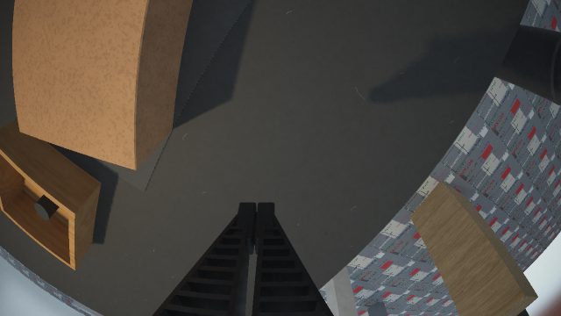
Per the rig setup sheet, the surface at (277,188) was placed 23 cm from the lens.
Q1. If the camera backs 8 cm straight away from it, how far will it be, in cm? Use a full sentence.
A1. Going by the figure you gave, it's 31 cm.

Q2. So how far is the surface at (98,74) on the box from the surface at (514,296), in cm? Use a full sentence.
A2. The 3D distance between the surface at (98,74) on the box and the surface at (514,296) comes to 129.9 cm.

